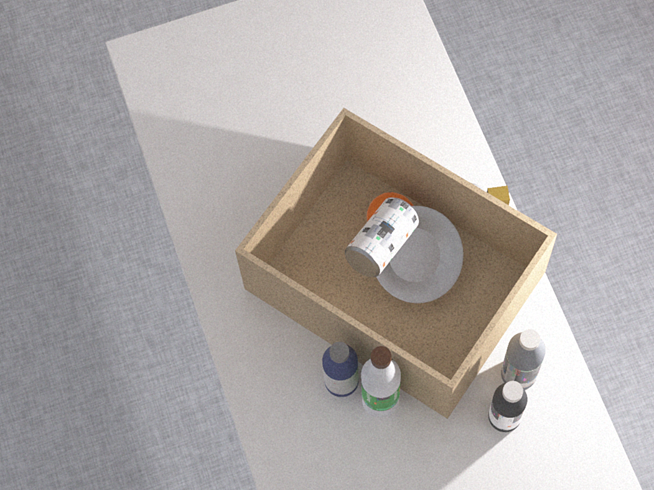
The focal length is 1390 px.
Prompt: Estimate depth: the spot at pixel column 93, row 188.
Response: 3.24 metres from the camera.

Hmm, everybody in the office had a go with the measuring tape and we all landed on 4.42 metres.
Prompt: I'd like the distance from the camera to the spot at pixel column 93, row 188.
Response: I'll go with the given 4.42 metres.

